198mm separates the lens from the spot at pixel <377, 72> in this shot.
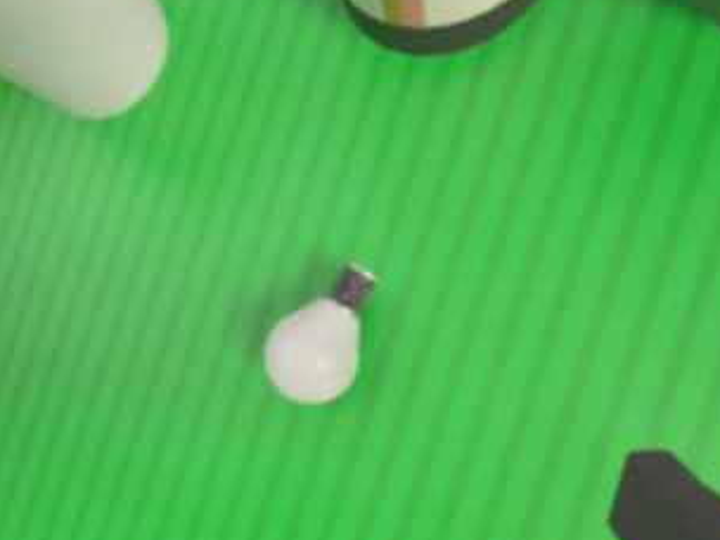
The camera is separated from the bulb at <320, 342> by 156mm.
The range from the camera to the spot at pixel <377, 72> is 198mm.
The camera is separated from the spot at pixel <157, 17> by 206mm.
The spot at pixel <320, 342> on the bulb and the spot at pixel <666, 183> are 98mm apart.
